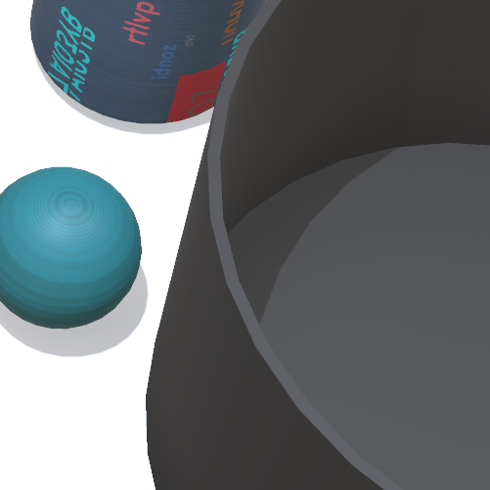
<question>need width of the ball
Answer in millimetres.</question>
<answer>about 42 mm</answer>
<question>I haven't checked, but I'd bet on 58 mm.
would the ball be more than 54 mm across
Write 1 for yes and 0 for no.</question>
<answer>0</answer>
